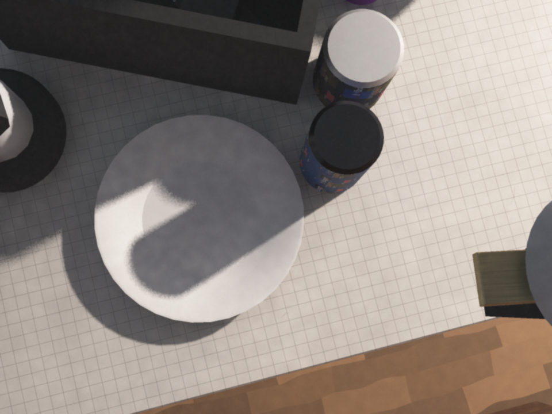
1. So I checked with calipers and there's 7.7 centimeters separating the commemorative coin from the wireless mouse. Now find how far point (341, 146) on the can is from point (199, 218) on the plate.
It's about 18.1 centimeters.
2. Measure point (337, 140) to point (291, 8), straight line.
About 20.6 centimeters apart.
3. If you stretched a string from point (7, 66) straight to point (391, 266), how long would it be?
I'd say 44 centimeters.
